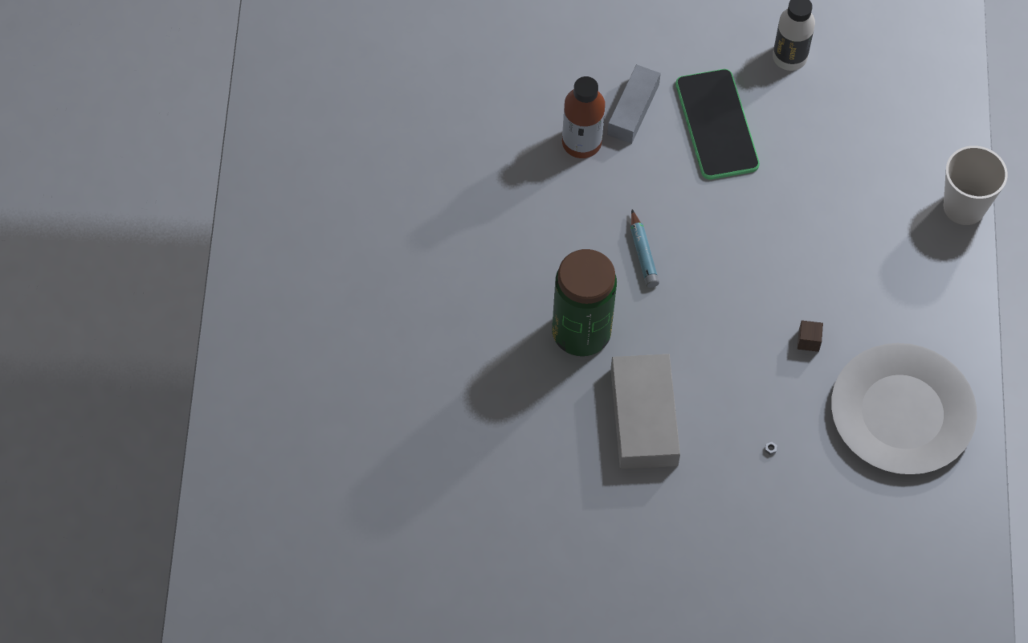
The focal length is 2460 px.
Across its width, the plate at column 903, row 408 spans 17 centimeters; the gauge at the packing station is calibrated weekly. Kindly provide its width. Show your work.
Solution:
Real size ≈ 17.0 cm (from the question)
Answer: 17.0 cm
